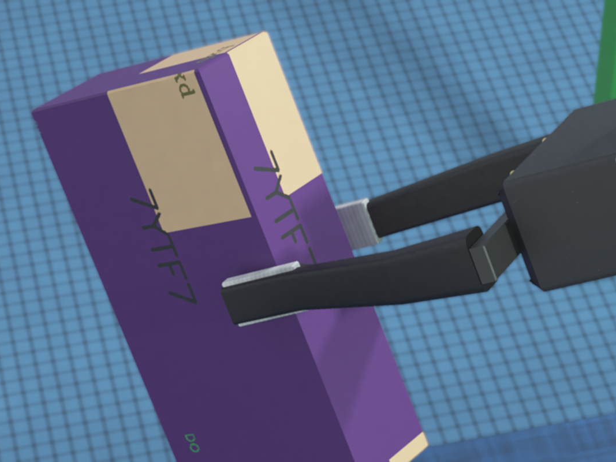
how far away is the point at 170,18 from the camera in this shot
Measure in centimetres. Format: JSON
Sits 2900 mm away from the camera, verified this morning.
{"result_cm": 290}
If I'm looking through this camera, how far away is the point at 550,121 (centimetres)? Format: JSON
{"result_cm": 276.5}
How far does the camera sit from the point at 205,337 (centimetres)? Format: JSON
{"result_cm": 96.9}
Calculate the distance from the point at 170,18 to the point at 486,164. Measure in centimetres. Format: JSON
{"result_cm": 196.2}
